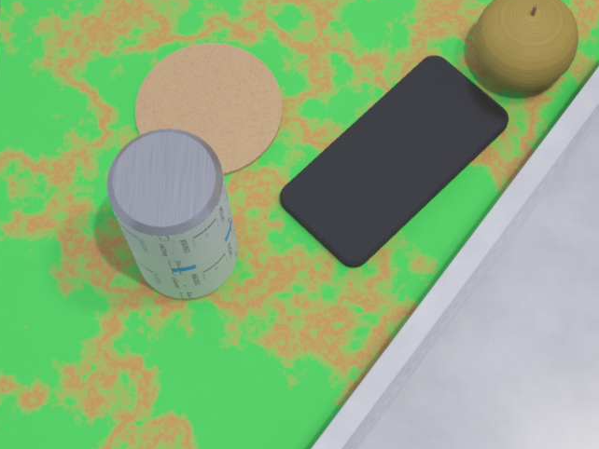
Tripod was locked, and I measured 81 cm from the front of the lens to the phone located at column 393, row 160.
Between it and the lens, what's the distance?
81 cm
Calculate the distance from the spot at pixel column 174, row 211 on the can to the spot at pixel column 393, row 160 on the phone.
roughly 18.8 cm
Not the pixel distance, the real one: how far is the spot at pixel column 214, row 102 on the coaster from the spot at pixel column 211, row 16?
roughly 6.9 cm
